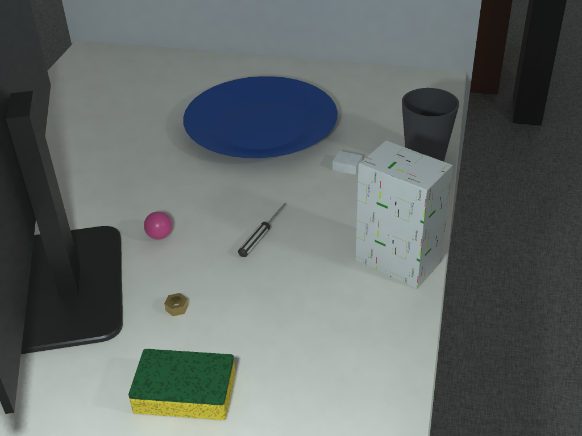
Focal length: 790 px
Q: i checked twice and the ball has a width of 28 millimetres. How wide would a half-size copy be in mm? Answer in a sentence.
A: It works out to 14 millimetres.
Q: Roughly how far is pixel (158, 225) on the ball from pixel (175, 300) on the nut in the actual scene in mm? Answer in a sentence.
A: I get 94 millimetres.
